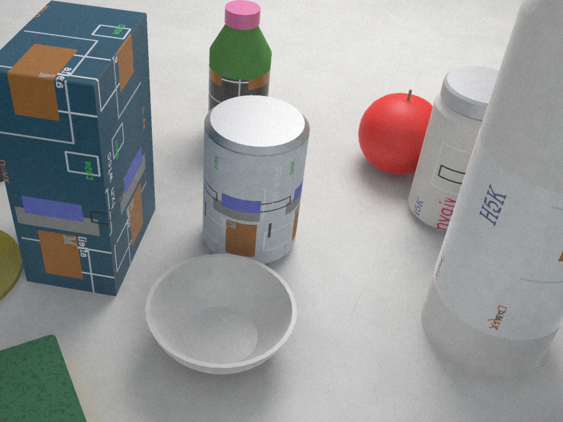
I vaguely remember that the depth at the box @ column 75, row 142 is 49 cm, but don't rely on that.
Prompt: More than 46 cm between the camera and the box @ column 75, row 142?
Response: no

